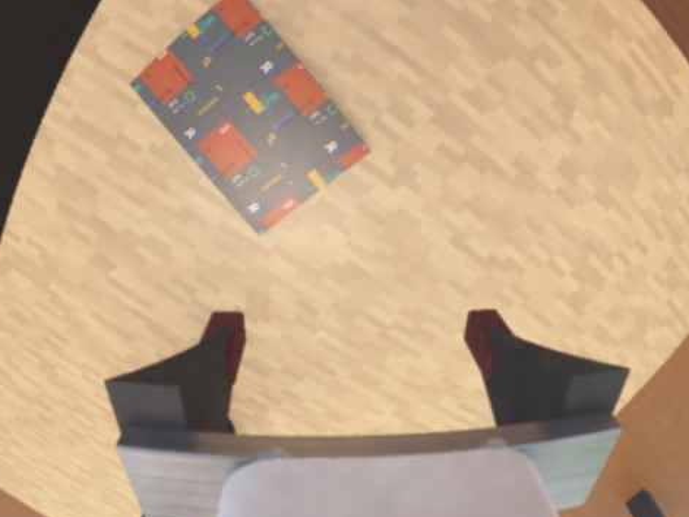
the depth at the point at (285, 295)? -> roughly 407 mm
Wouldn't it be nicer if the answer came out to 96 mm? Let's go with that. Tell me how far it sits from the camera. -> roughly 407 mm
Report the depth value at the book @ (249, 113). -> roughly 334 mm
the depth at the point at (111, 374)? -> roughly 436 mm
